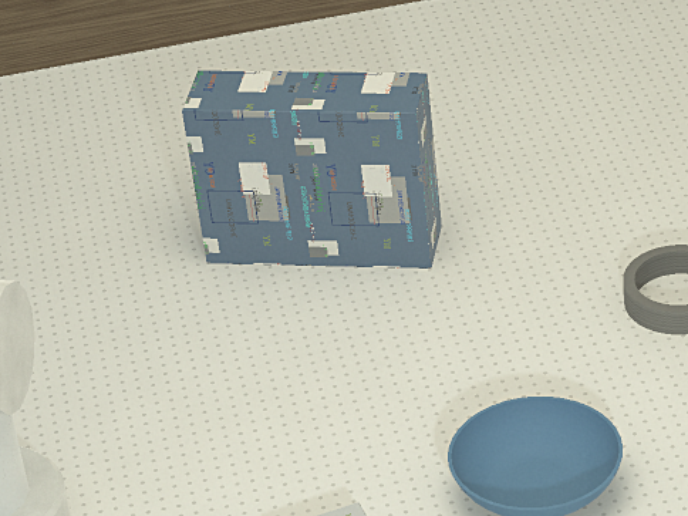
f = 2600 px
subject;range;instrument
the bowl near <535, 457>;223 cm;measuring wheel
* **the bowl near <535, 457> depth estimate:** 223 cm.
